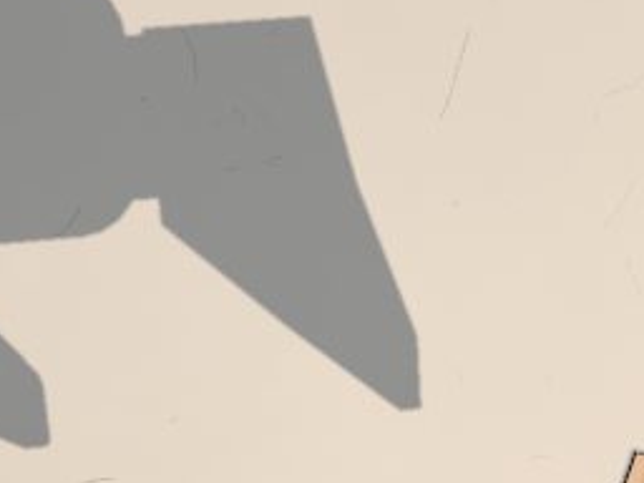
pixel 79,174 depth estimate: 0.16 m
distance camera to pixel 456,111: 0.16 m
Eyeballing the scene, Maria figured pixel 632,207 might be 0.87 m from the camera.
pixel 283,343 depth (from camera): 0.17 m
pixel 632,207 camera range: 0.17 m
